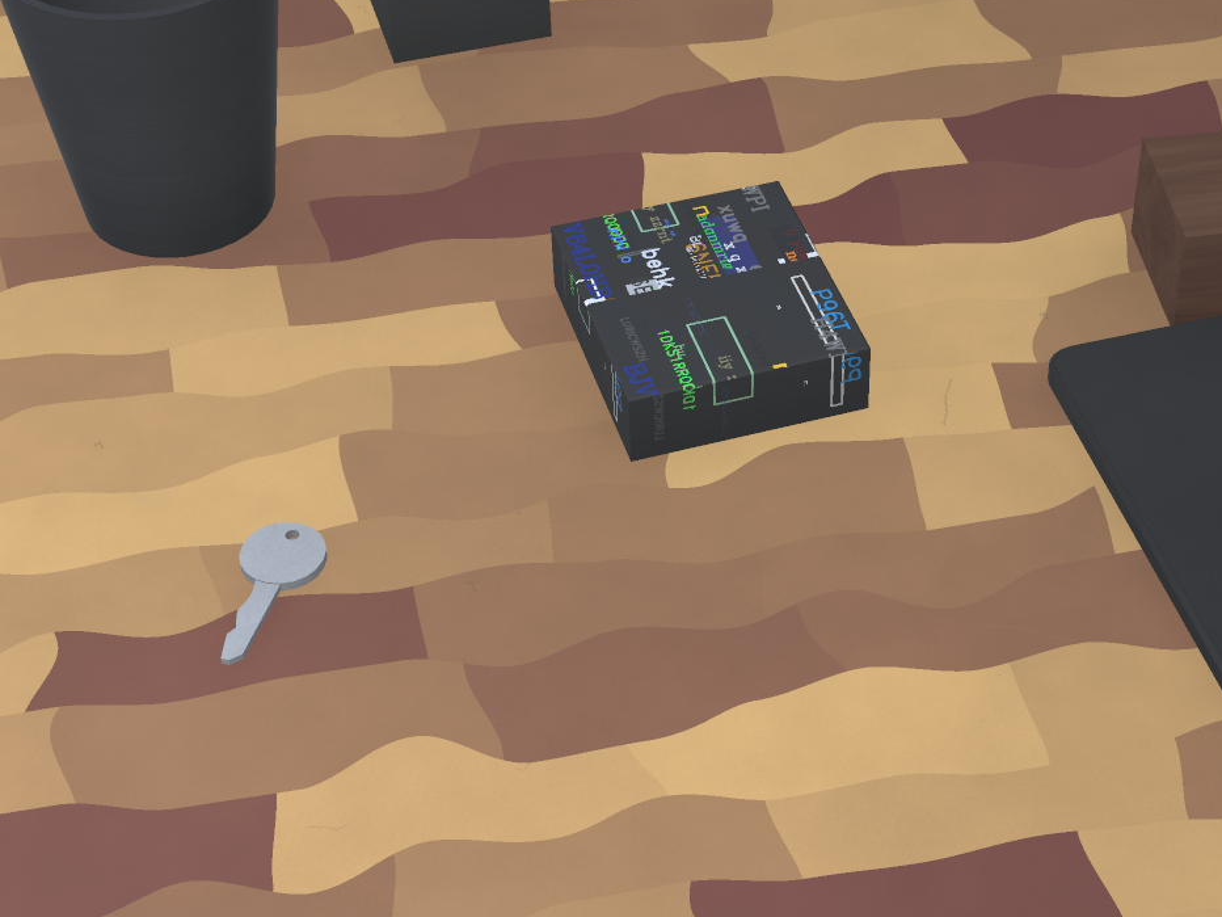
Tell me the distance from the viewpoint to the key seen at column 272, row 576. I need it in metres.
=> 0.76 m
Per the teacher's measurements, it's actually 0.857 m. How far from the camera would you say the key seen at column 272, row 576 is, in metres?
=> 0.857 m
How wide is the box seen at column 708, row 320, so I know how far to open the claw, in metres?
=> 0.088 m
